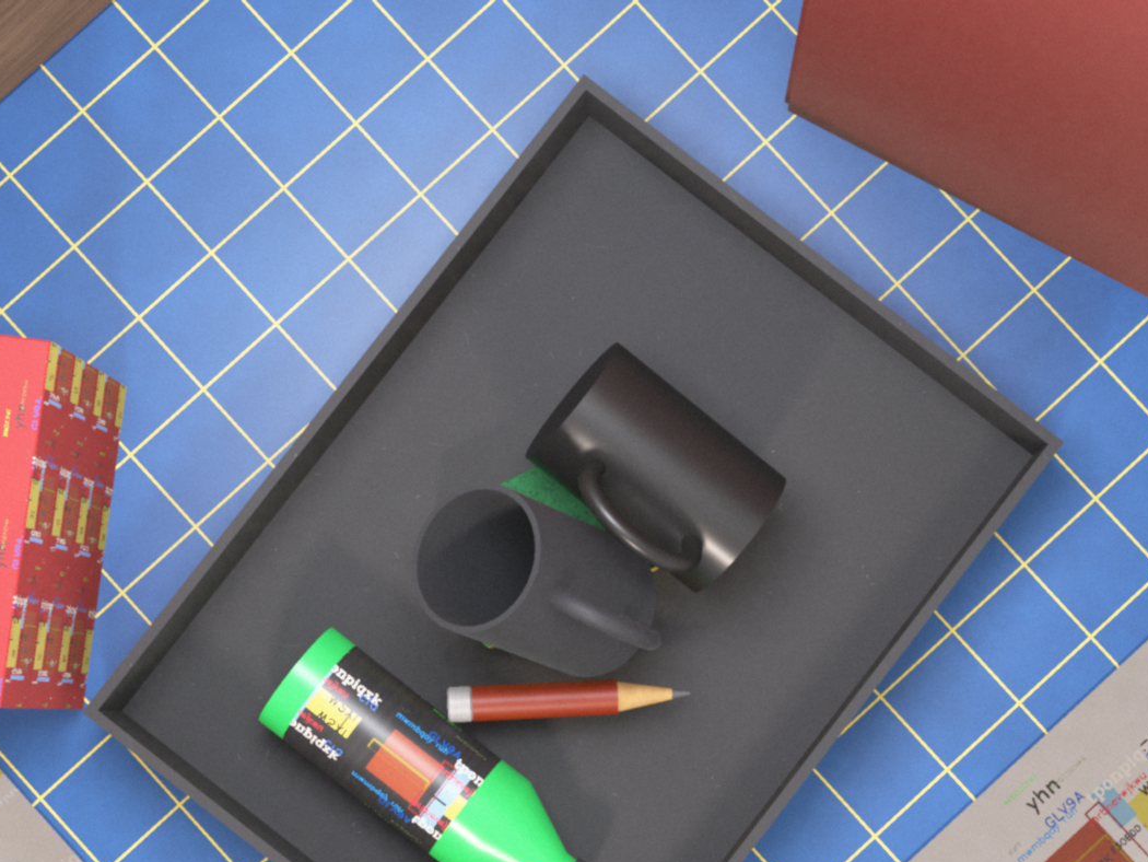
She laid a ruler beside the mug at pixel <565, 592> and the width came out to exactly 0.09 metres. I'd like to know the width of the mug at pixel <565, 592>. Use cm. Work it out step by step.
Actual size = 9.0 cm (your figure)
No estimate is needed, so the answer is 9.0 cm.
